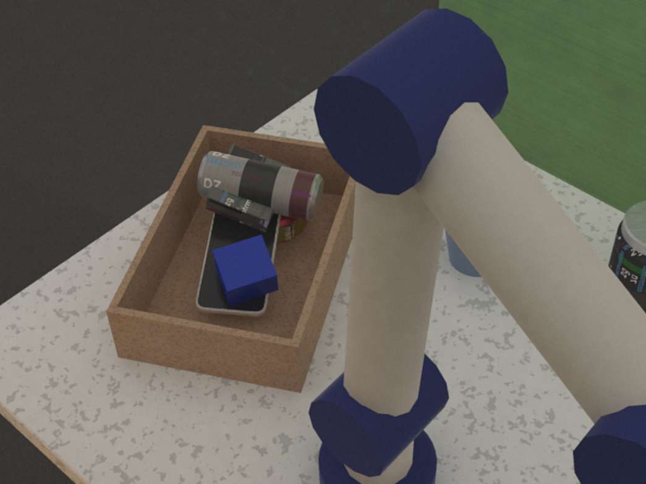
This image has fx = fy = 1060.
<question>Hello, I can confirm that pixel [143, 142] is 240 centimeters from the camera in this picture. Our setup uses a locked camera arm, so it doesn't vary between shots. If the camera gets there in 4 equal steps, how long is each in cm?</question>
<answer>60 cm</answer>
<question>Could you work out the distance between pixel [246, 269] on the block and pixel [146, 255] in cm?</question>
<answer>9.5 cm</answer>
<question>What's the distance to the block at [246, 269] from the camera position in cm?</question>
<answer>95.1 cm</answer>
